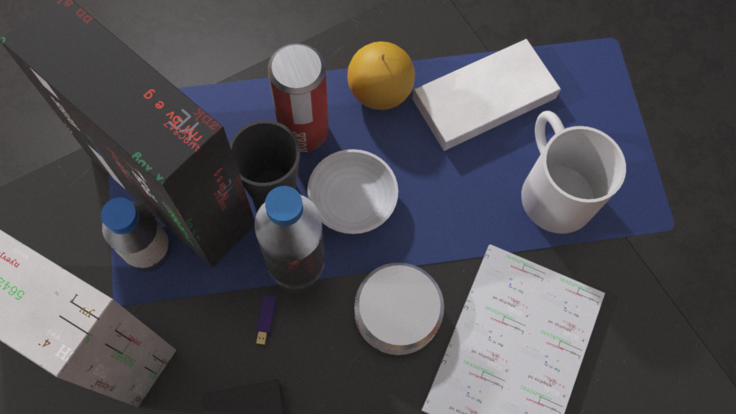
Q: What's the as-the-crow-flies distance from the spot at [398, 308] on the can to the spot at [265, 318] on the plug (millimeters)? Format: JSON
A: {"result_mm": 130}
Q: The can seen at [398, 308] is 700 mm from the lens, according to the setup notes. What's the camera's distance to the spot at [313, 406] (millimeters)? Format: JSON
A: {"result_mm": 700}
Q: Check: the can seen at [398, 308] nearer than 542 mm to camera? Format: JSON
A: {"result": false}
